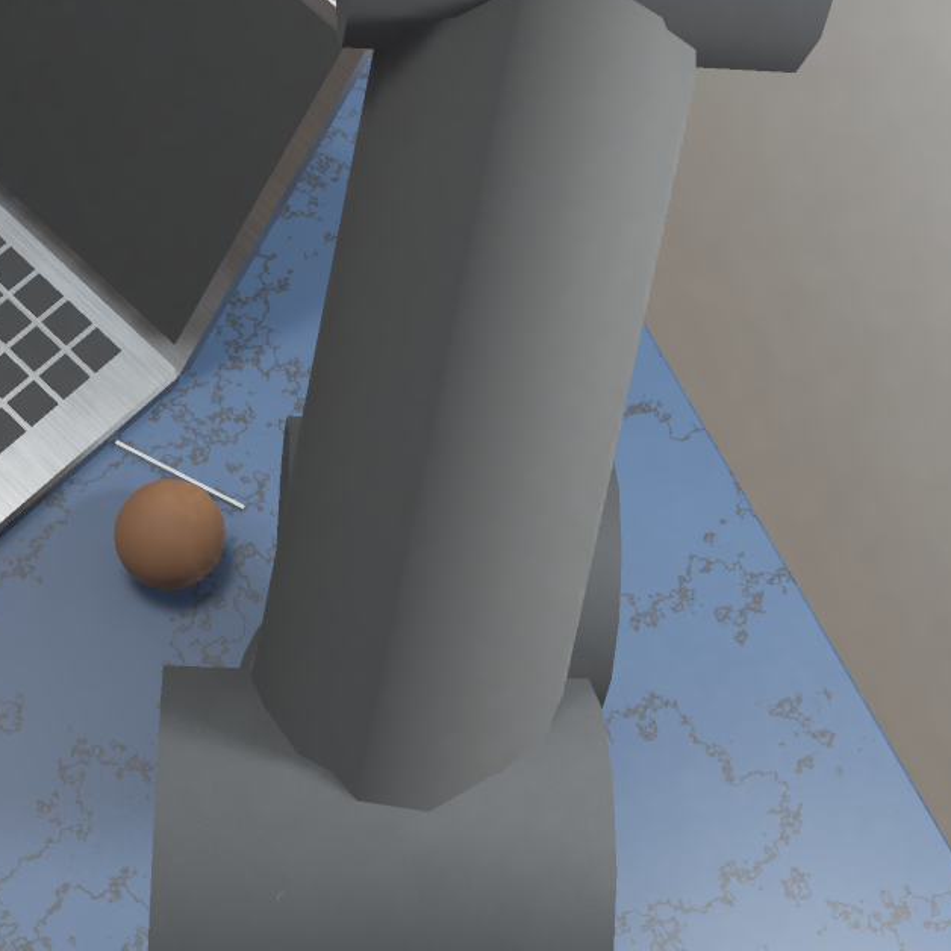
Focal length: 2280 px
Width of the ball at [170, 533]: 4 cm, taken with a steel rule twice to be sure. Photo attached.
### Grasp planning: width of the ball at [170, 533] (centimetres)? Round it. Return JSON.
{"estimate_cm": 4}

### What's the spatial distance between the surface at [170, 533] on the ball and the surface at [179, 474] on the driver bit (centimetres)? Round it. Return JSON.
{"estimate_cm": 5}

